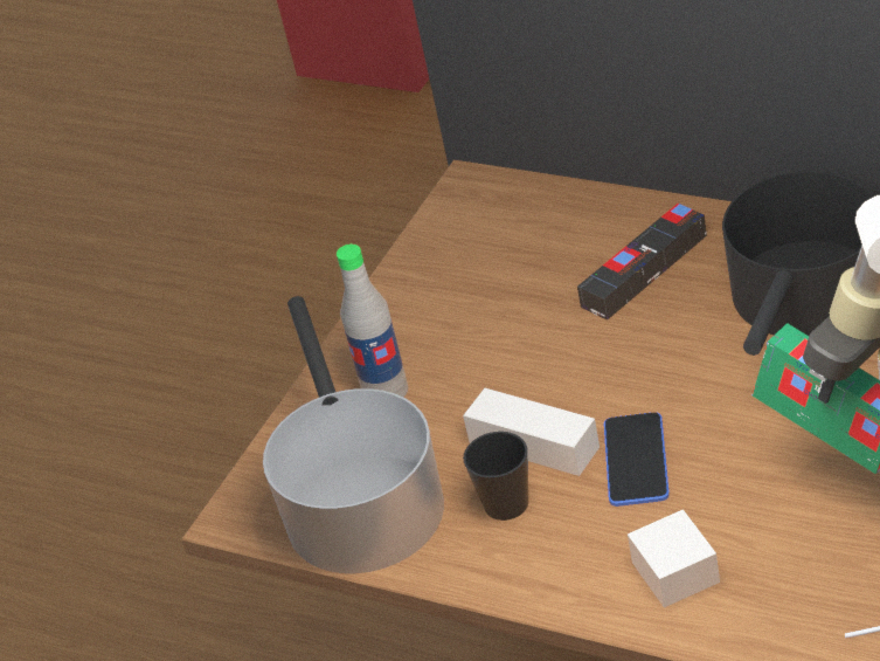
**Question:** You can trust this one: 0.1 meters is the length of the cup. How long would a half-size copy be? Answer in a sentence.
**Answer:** Going by the figure you gave, it's 0.05 meters.

